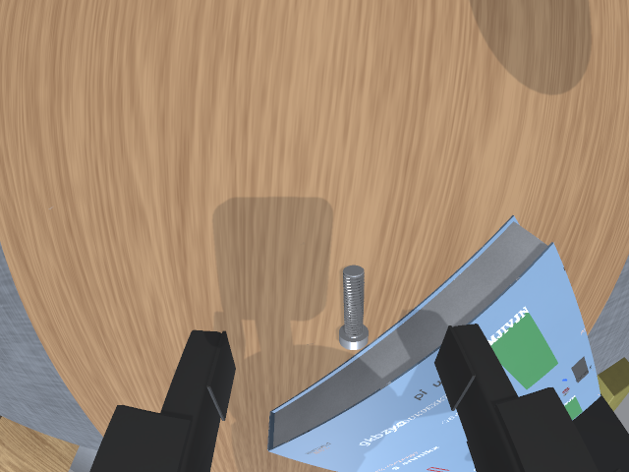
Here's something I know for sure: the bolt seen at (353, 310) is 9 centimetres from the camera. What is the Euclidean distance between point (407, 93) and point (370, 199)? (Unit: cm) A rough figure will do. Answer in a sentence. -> The distance from point (407, 93) to point (370, 199) is 3 centimetres.
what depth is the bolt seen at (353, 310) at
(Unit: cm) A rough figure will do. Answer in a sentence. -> The range from the camera to the bolt seen at (353, 310) is 9 centimetres.
